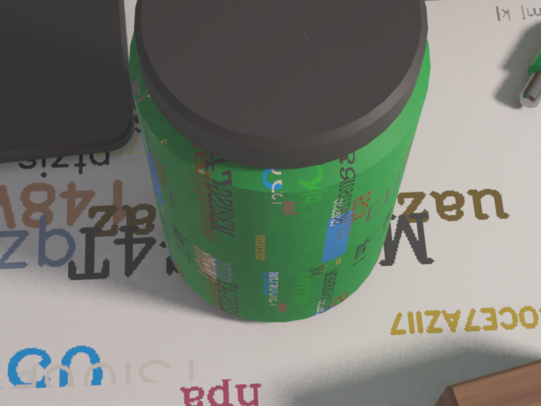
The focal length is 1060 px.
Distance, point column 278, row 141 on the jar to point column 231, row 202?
approx. 0.033m
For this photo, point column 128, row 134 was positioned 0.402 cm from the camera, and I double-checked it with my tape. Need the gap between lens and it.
That 0.402 cm doesn't fit this picture. I'd estimate 0.402m.
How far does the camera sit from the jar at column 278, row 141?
approx. 0.257m
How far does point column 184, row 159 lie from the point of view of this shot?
approx. 0.276m
